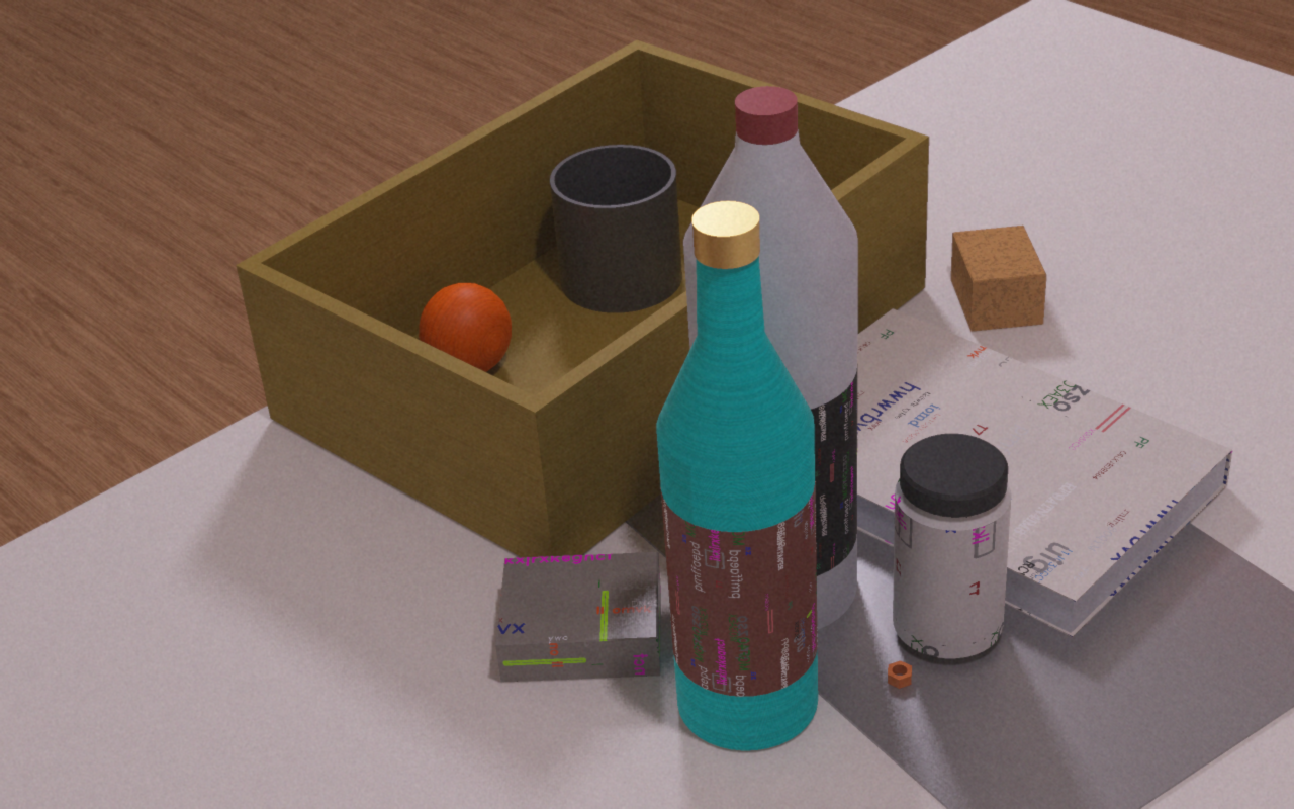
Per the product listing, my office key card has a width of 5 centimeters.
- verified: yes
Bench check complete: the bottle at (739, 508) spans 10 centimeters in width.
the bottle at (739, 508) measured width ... 10 centimeters.
